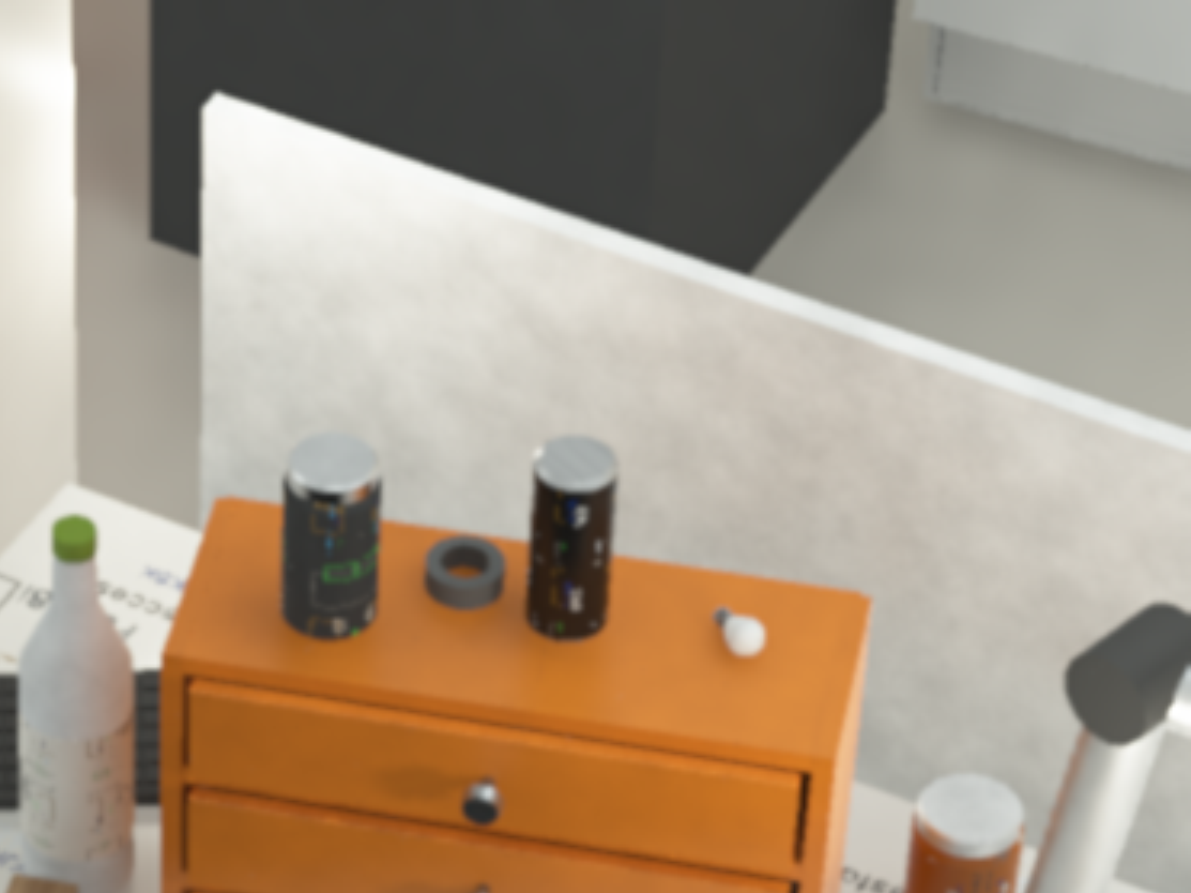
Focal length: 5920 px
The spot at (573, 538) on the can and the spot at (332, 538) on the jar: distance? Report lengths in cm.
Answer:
15 centimetres
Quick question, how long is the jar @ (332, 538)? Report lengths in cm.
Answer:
14 centimetres
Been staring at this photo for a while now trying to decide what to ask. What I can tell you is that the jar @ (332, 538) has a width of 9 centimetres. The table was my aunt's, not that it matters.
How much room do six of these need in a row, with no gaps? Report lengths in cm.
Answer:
54 centimetres
